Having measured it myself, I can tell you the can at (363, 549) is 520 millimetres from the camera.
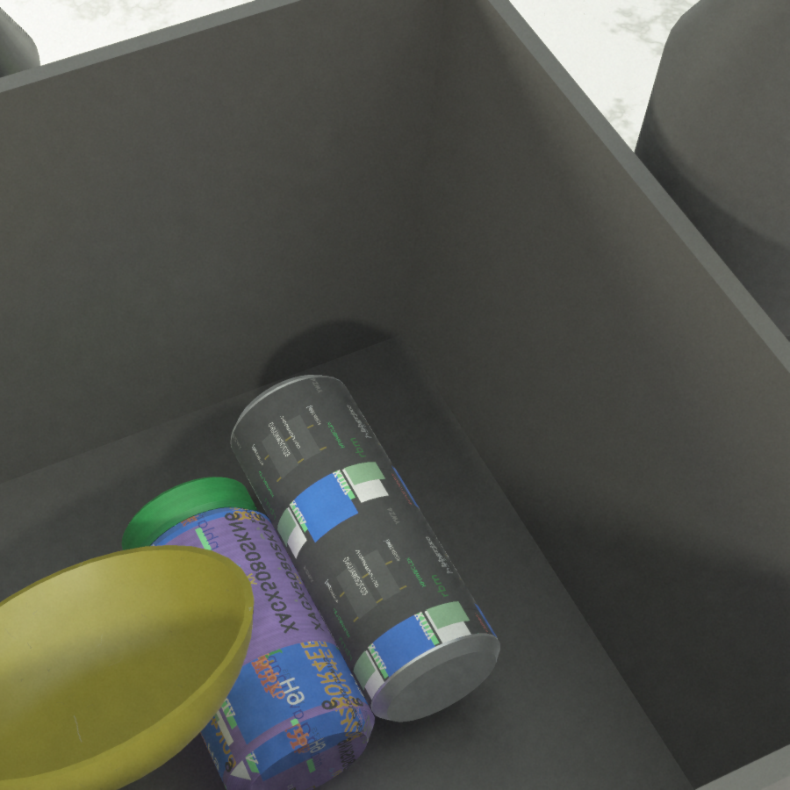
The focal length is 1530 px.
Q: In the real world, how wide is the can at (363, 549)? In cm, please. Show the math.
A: Depth ≈ 52.0 cm (your figure)
Endpoints: (303, 580), (419, 510)
Apparent size = √((419 − 303)² + (580 − 510)²) = 135 px
Actual size = depth × apparent size ÷ focal length = 52.0 × 135 ÷ 1530 = 4.6 cm
